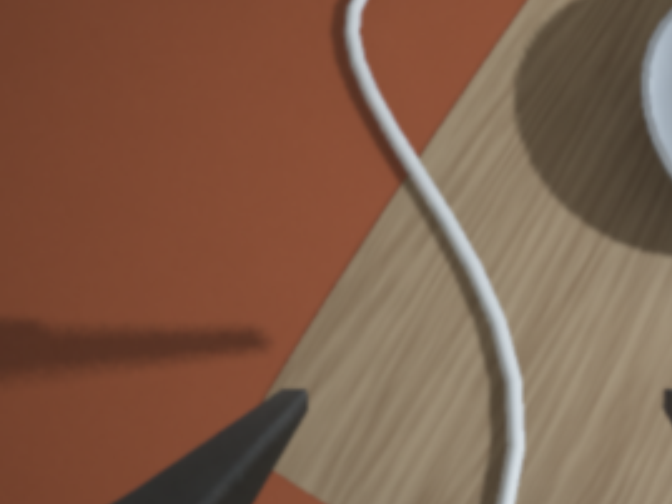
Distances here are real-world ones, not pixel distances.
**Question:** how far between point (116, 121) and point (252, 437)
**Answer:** ~20.9 cm.

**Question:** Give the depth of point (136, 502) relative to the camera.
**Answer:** ~10.2 cm.

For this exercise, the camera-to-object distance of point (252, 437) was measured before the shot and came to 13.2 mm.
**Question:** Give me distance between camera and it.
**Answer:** That 13.2 mm doesn't fit this picture. I'd estimate 13.2 cm.

